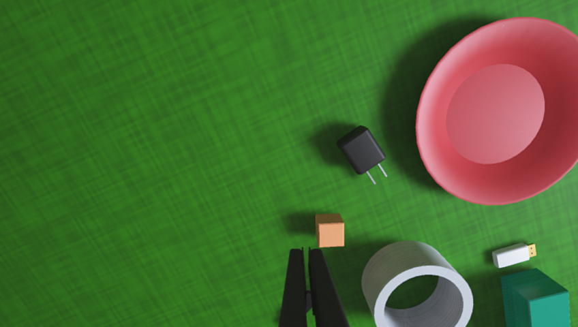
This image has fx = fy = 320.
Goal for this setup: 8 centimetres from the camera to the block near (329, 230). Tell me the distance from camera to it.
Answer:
30.3 centimetres
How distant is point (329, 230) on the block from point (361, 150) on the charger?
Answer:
8.2 centimetres
